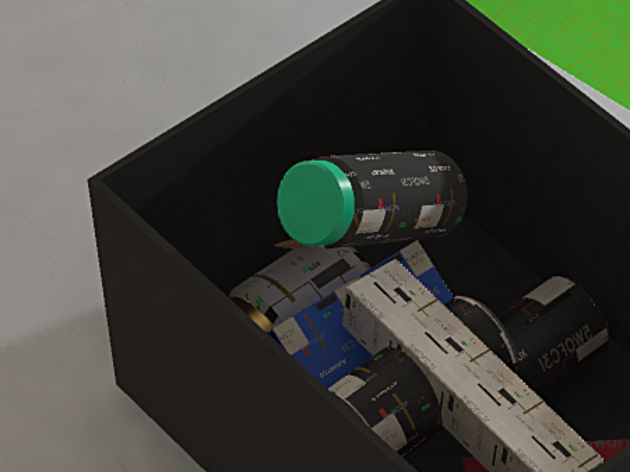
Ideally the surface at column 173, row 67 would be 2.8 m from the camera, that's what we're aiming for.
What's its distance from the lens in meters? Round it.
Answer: 2.2
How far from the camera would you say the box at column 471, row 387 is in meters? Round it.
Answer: 1.8
